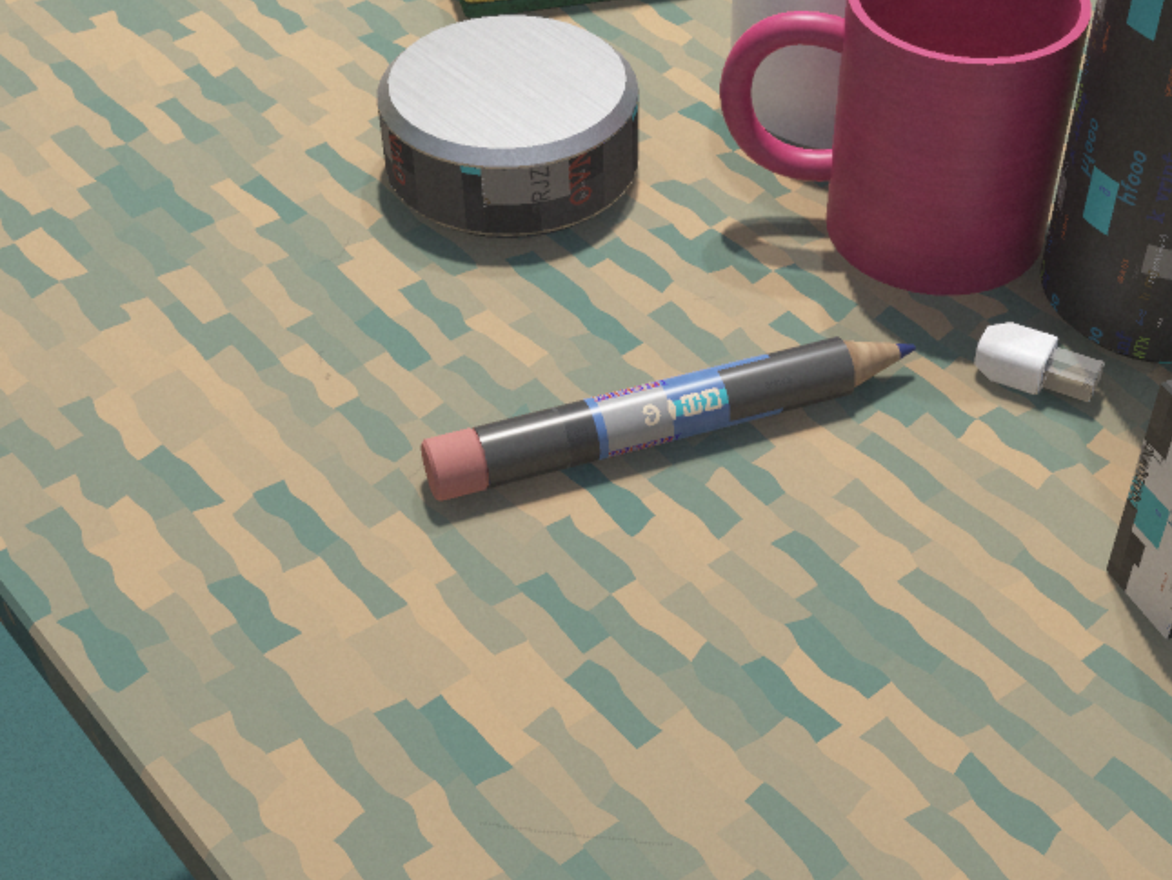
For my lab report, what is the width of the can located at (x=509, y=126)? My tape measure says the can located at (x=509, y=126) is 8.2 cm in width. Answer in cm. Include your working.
Actual span = 8.2 cm, as given
So the width is 8.2 cm.
